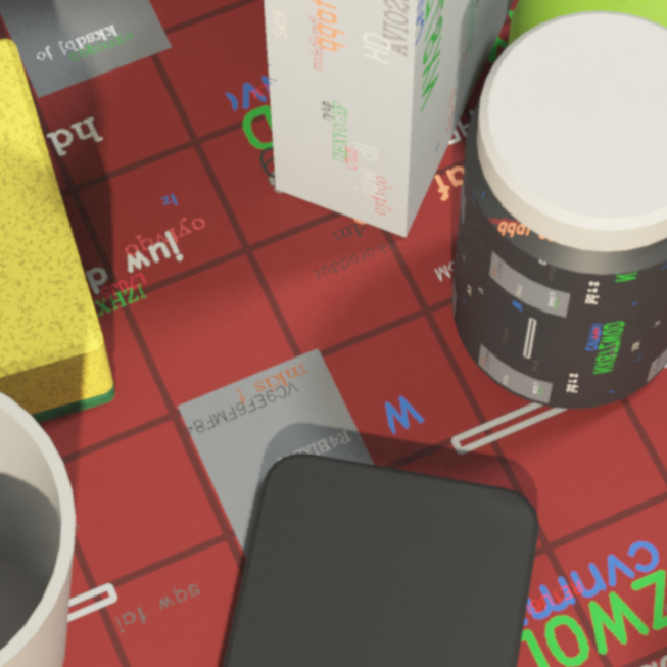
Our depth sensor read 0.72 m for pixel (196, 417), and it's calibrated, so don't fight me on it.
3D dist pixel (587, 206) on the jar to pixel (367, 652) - 0.156 m
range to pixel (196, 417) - 0.72 m
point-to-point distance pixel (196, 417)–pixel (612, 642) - 0.145 m
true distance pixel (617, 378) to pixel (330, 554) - 0.101 m
